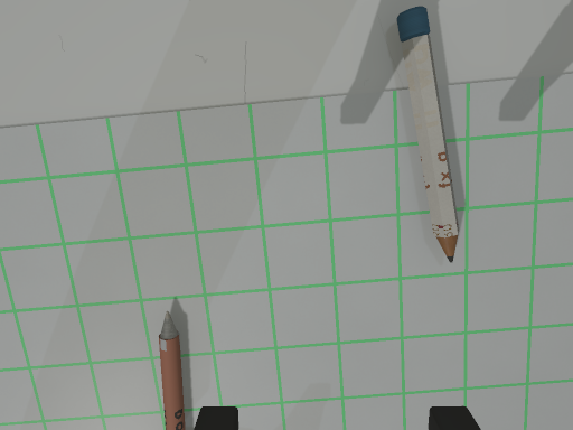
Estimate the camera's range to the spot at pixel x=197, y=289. 16.4 centimeters
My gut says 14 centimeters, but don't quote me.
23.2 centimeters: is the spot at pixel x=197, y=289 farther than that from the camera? no
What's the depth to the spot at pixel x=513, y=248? 15.9 centimeters
